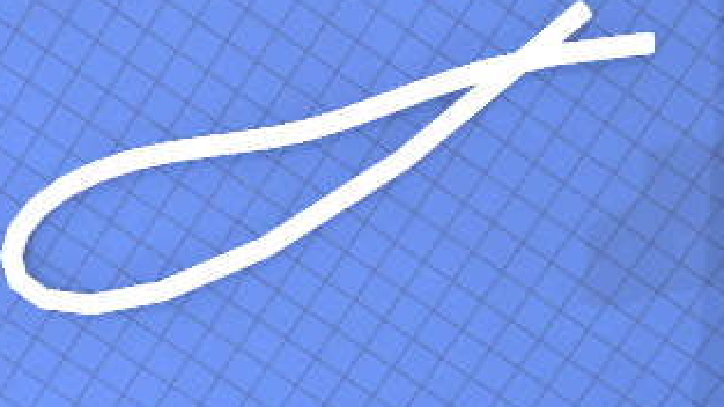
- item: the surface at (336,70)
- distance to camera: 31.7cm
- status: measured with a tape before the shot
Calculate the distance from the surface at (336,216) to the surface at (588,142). around 9.6cm
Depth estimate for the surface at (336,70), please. 31.7cm
